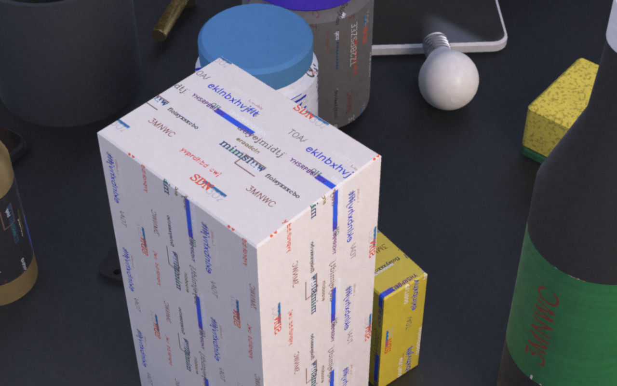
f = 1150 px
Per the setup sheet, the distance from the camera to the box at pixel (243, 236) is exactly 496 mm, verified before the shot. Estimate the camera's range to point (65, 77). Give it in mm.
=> 822 mm from the camera.
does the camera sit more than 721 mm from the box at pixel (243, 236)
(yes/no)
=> No
